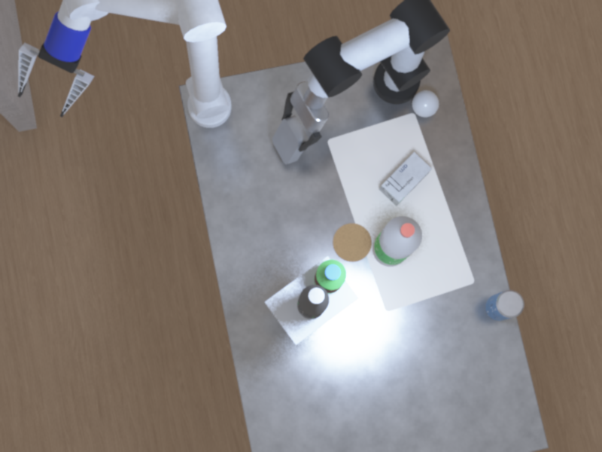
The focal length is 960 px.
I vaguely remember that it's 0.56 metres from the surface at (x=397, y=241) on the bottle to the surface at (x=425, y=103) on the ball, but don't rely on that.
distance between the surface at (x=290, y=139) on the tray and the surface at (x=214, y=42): 0.44 metres
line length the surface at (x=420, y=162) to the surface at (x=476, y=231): 0.23 metres
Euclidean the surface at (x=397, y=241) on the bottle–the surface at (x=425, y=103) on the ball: 0.44 metres
